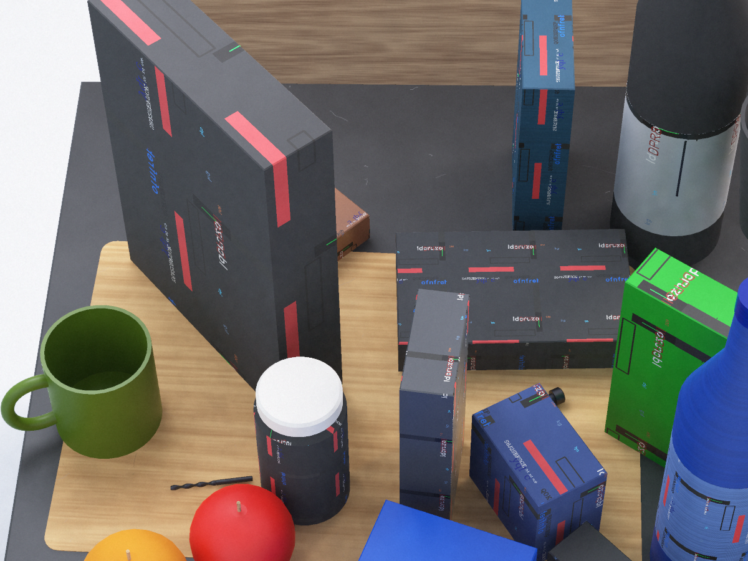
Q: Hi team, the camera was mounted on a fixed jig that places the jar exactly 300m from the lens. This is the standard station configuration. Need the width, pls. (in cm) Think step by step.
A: 300m can't be right, so I'll go by the picture.
Depth: about 137.4 cm
Opposite edges: (256, 443), (348, 439)
Size in the image = sqrt((348 - 256)^2 + (443 - 439)^2) = 92 px
Focal length: about 2010 px
Actual size = depth * size in the image / focal length = 137.4 * 92 / 2010 = 6.3 cm
